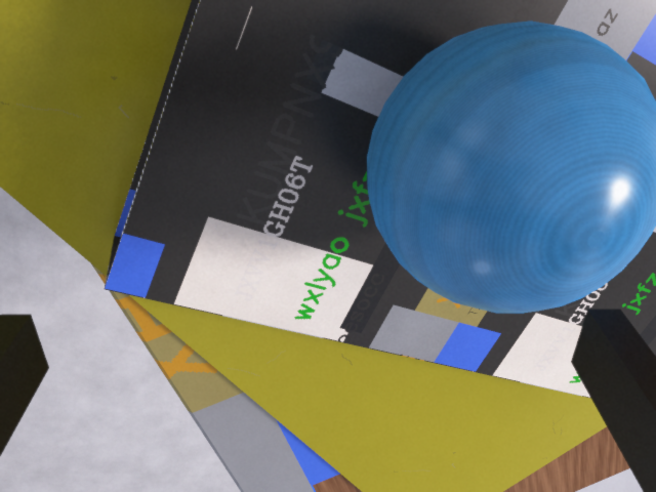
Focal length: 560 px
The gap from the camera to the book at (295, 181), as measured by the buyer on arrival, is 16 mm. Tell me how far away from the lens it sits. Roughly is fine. About 16 centimeters, going by the photo. Is 16 mm a typo?
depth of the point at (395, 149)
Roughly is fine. approx. 12 centimeters
